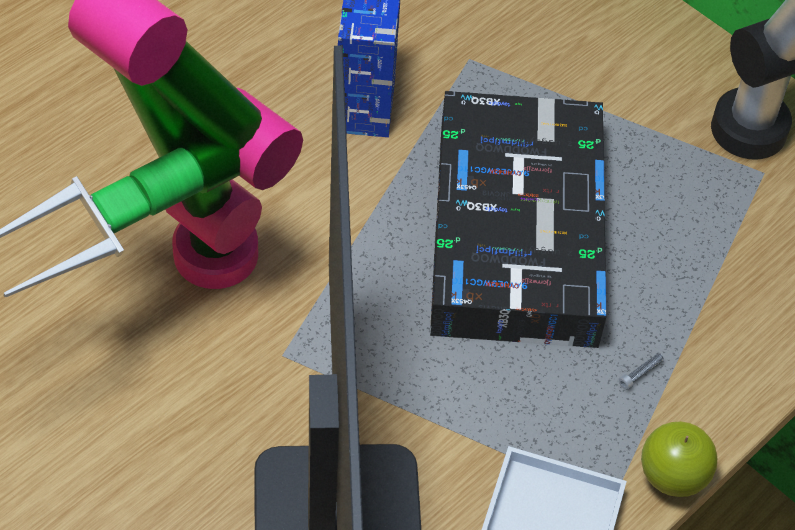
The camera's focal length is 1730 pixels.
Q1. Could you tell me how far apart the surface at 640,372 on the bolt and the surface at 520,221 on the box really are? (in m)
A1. Measured in 3D, the distance from the surface at 640,372 on the bolt to the surface at 520,221 on the box is 0.21 m.

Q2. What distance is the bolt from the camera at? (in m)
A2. The bolt is at a depth of 1.89 m.

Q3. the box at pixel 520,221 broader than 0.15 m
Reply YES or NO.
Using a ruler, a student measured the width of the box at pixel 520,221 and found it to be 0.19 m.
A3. YES

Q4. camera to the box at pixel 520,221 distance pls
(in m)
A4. Seen from the camera, the box at pixel 520,221 lies at a depth of 1.96 m.

